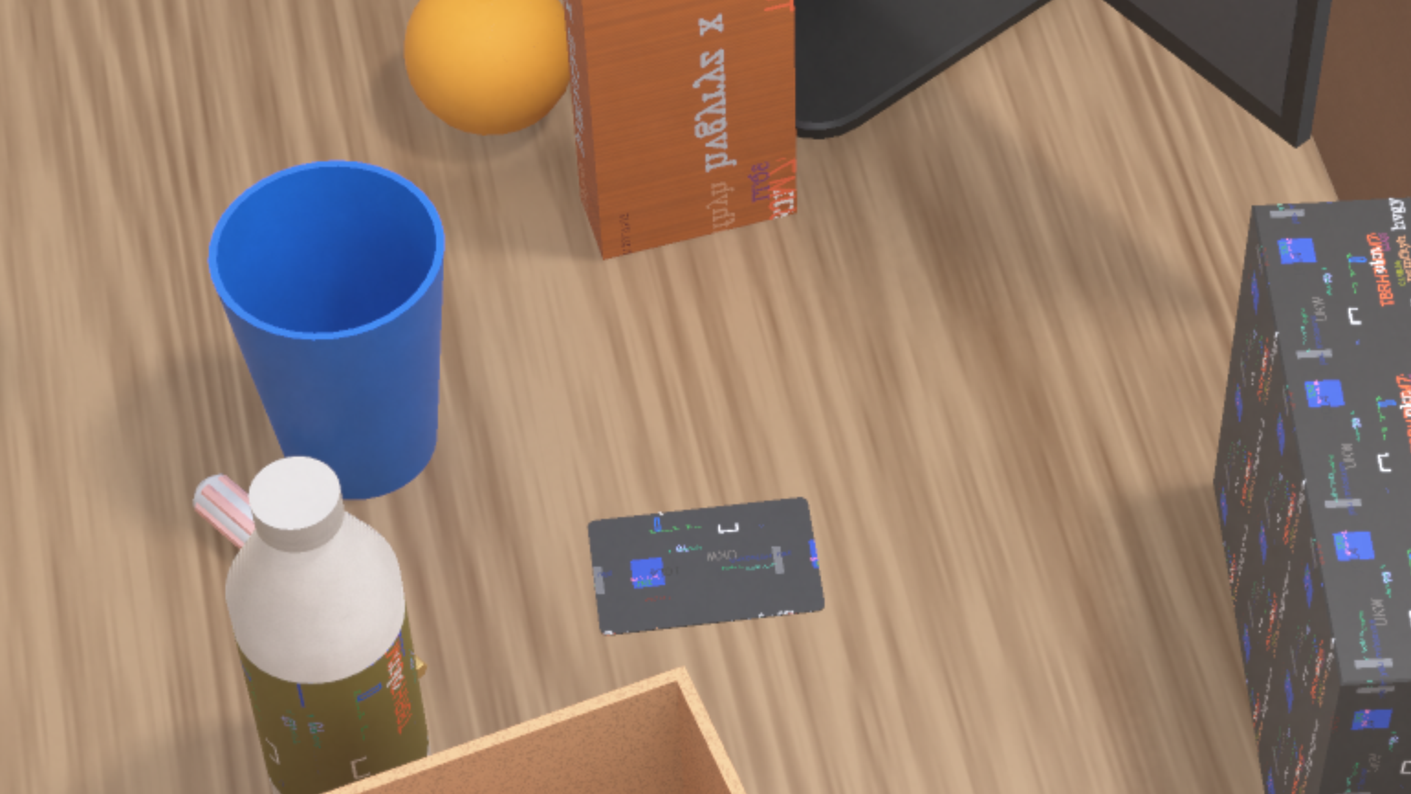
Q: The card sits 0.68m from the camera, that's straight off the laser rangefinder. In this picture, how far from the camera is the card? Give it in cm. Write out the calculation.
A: Depth: about 68.0 cm (from the question)
There's nothing to calculate: the depth is 68.0 cm.
